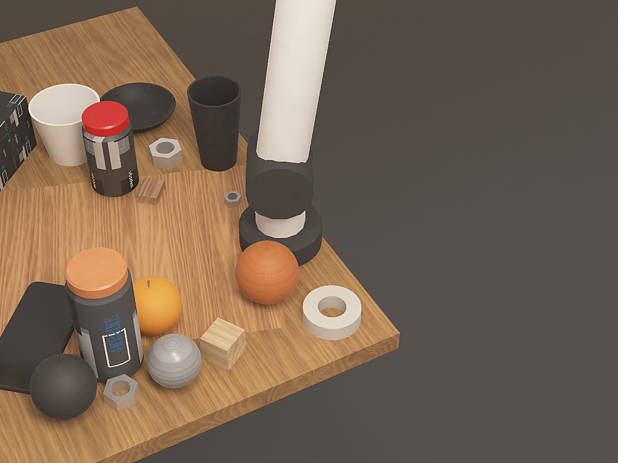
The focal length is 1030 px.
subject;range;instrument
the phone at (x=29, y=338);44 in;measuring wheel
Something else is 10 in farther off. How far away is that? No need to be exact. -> 54 in
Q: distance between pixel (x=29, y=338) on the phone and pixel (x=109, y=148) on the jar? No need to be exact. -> 10 in
